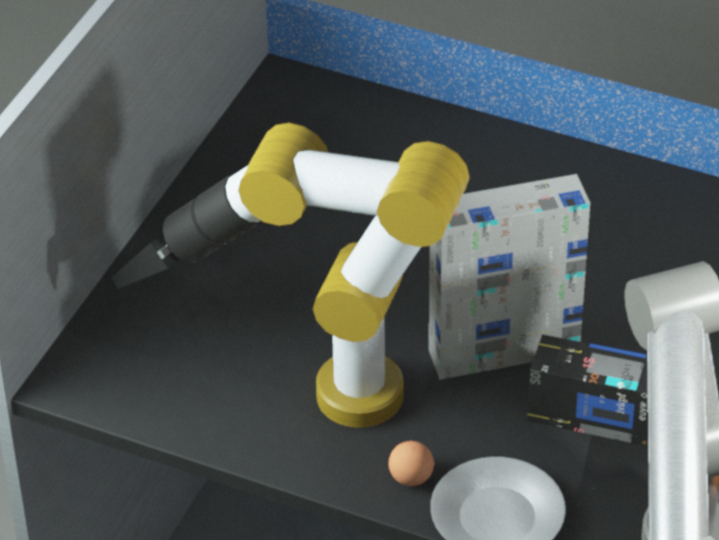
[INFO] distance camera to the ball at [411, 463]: 10.3 feet
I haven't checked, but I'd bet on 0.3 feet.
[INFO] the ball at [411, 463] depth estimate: 10.3 feet
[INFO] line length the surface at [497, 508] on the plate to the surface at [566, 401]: 0.6 feet
